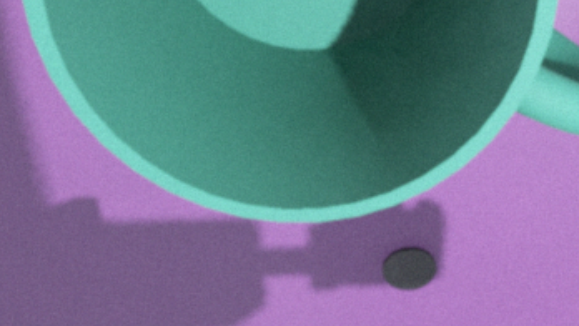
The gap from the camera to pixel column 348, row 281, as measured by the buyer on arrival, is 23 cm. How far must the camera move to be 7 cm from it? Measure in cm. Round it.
16 cm
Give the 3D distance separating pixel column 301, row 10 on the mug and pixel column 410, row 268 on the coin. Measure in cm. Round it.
around 10 cm
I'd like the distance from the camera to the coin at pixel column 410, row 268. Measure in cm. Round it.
around 22 cm
